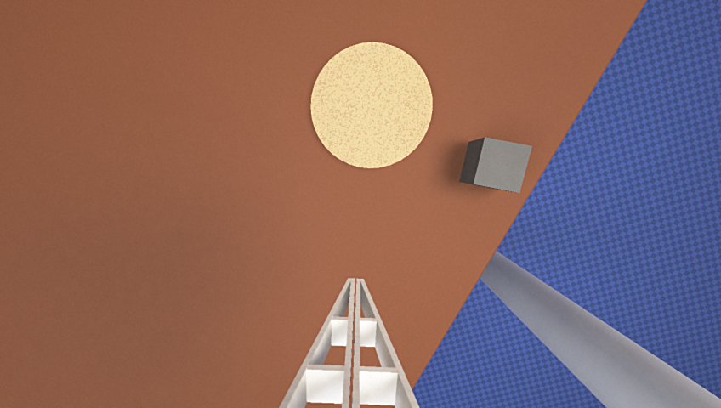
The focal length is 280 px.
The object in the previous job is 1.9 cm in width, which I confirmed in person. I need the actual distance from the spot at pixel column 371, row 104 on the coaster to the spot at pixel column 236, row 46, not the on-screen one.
12.8 cm

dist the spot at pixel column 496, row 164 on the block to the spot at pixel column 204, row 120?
25 cm

